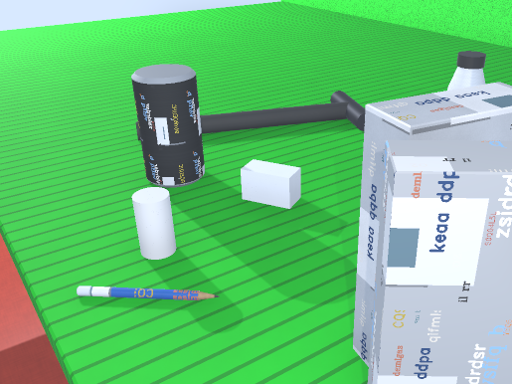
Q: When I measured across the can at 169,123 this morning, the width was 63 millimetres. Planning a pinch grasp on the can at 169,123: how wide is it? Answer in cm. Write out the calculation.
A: True size ≈ 6.3 cm, as given
So the width is 6.3 cm.
